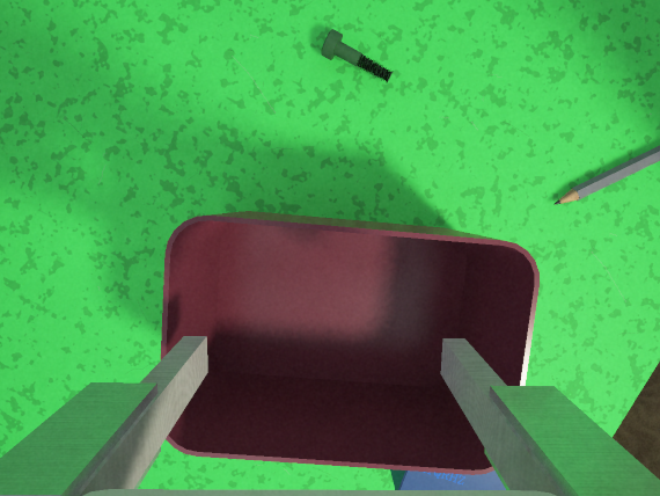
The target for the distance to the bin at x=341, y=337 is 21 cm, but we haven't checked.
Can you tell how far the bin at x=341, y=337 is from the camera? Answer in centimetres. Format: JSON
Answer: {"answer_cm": 25.1}
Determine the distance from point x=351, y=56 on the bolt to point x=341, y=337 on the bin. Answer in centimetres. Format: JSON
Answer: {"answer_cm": 16.9}
